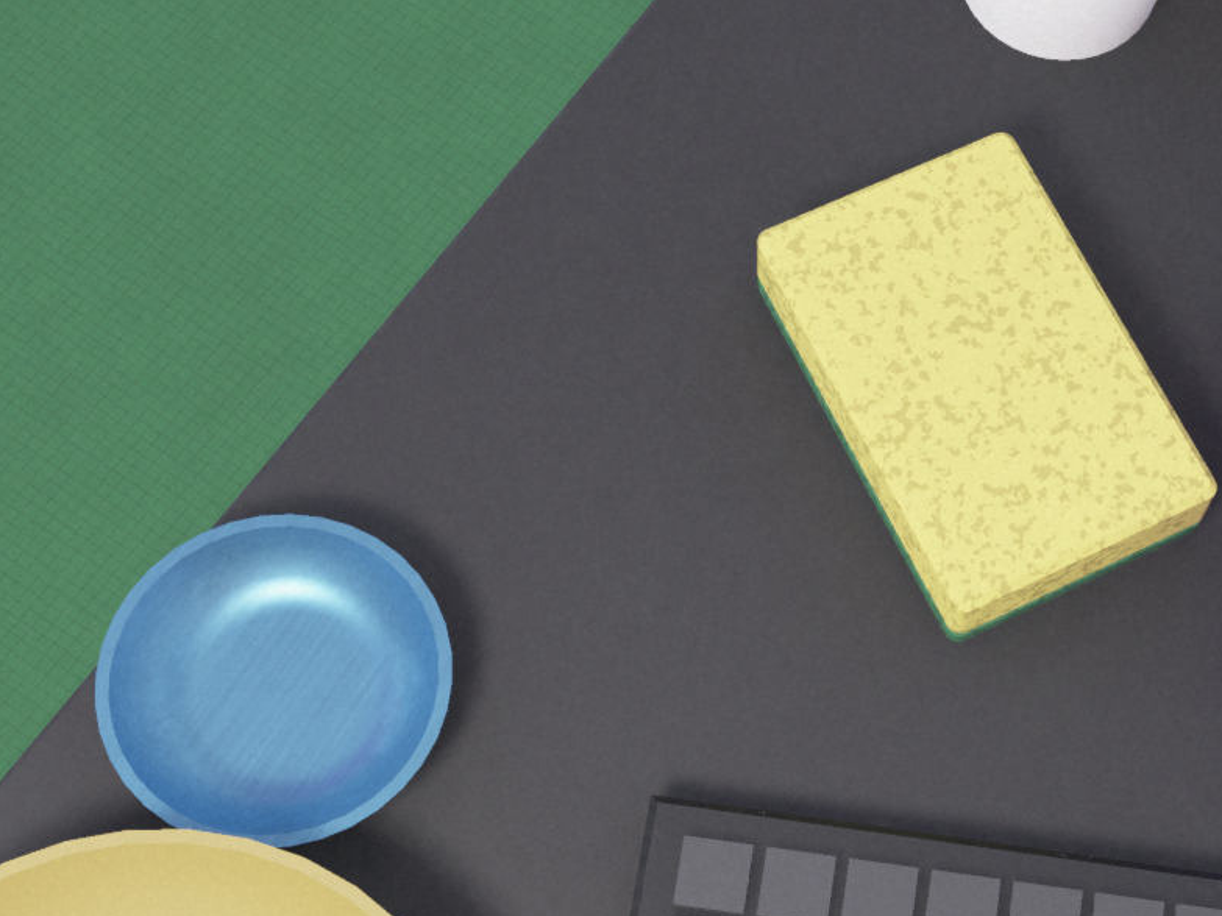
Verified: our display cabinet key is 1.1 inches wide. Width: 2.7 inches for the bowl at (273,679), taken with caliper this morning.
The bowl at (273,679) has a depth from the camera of 17.9 inches.
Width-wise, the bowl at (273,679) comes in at 2.7 inches.
